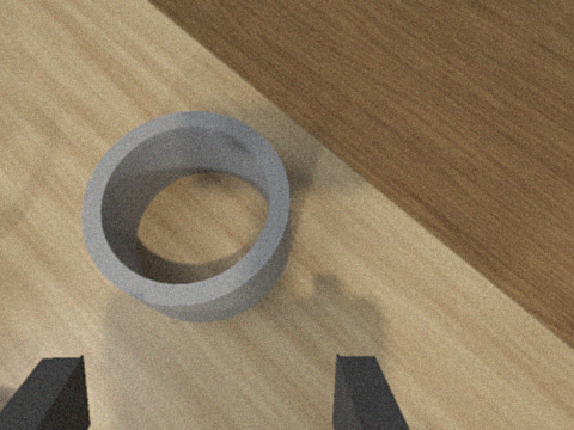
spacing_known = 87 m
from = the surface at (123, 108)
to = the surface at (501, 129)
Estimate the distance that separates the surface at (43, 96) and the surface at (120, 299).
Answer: 14.5 centimetres.
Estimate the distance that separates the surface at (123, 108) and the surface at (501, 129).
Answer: That 87 m doesn't fit this picture. I'd estimate 86.9 centimetres.
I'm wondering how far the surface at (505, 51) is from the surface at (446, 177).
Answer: 33.9 centimetres.
